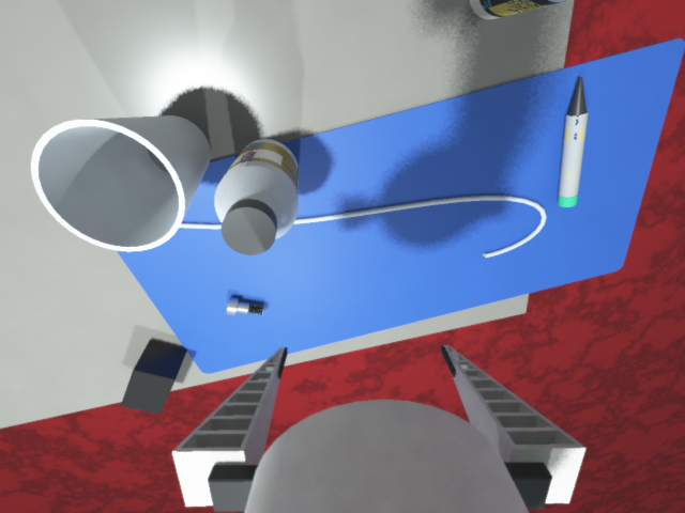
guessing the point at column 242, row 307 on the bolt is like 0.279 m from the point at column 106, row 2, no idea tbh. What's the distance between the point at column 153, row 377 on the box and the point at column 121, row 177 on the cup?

about 0.22 m

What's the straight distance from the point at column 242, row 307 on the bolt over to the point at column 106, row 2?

about 0.269 m

